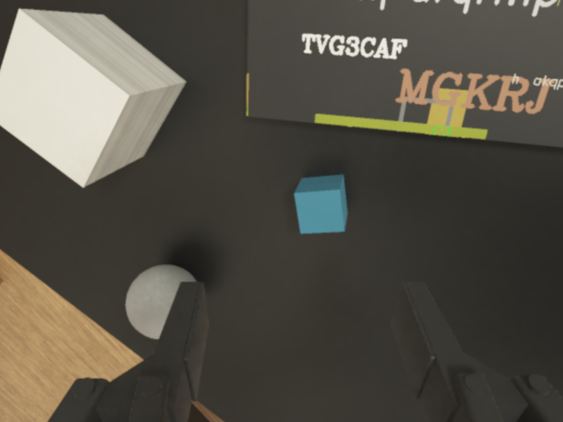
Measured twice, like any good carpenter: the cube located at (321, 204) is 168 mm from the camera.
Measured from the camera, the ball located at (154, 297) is 193 mm away.
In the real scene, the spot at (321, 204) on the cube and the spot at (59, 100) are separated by 110 mm, point to point.
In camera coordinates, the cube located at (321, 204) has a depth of 168 mm.
